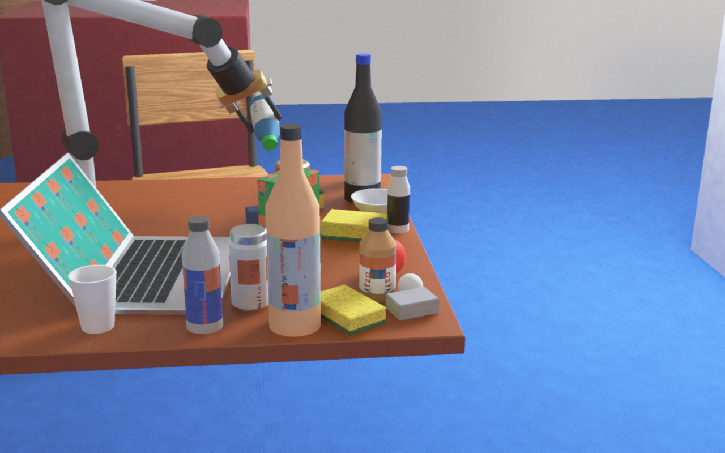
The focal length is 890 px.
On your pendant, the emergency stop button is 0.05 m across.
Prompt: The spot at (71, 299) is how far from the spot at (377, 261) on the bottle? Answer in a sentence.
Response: The segment joining the spot at (377, 261) on the bottle and the spot at (71, 299) has a length of 0.46 m.

